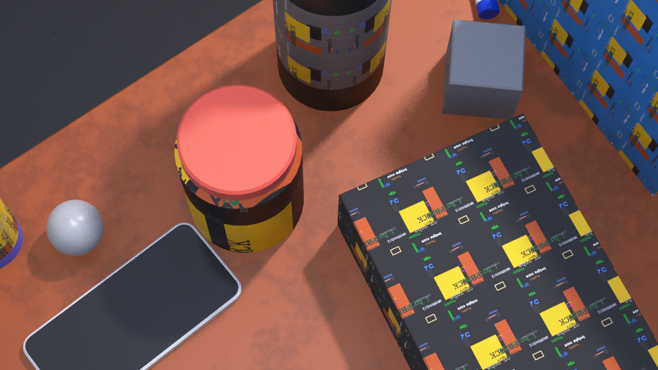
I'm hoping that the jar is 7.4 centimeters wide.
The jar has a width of 8.6 centimeters.
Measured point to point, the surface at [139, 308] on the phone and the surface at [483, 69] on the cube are 32 centimeters apart.
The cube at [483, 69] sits 87.8 centimeters from the camera.
